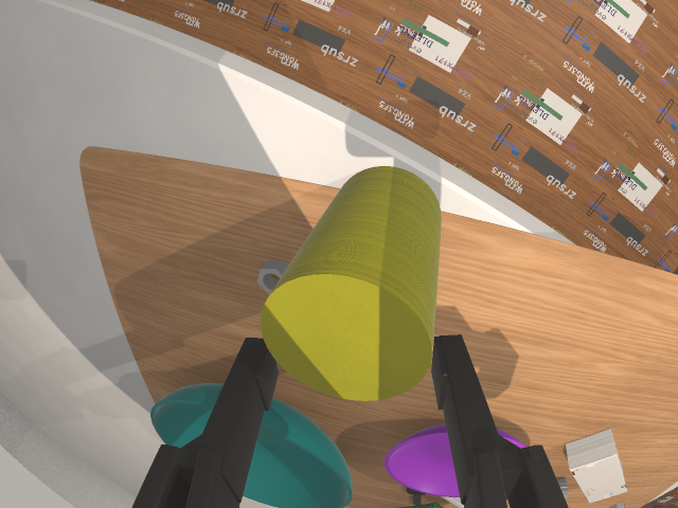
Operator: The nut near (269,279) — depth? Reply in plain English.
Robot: It's 7.8 inches away.
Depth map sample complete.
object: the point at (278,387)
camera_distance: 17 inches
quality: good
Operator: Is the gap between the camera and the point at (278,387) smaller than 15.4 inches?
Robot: No
